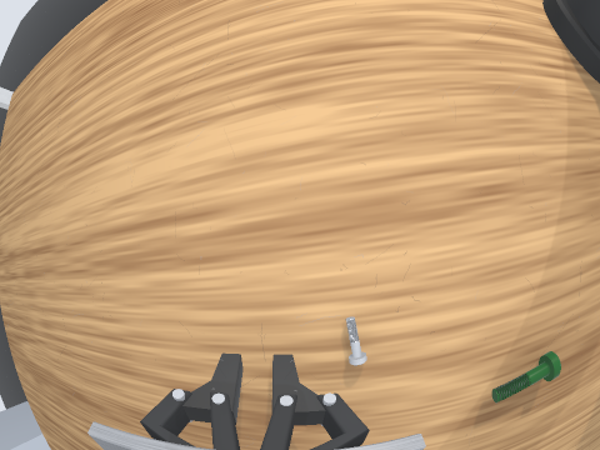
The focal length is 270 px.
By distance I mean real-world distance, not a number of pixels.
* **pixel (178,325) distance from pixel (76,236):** 103 mm
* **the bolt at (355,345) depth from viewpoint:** 101 mm
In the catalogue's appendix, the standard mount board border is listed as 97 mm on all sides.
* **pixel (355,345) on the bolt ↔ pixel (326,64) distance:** 128 mm
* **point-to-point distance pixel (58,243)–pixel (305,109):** 202 mm
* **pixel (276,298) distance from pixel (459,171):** 98 mm
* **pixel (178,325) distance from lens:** 122 mm
